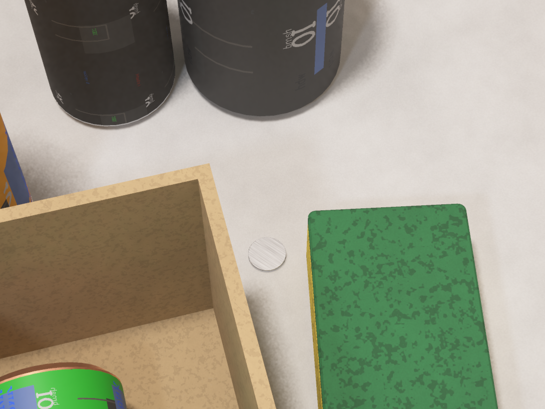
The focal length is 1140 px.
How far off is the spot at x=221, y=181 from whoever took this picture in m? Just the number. 0.574
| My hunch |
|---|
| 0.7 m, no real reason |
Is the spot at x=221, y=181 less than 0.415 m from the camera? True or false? False
